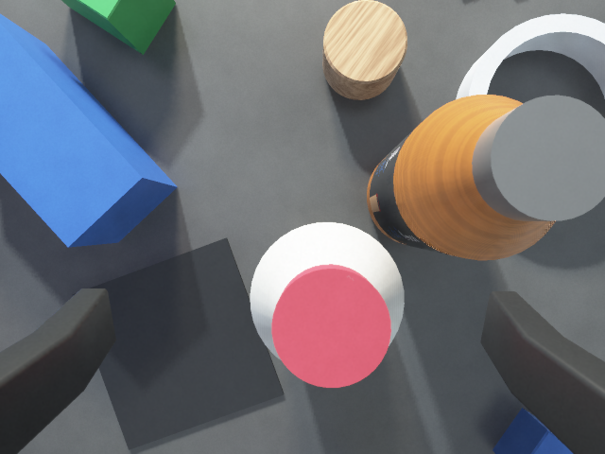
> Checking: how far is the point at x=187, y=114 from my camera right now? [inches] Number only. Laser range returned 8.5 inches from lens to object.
8.5
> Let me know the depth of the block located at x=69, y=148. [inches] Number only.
6.8
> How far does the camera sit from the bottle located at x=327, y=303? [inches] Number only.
3.7
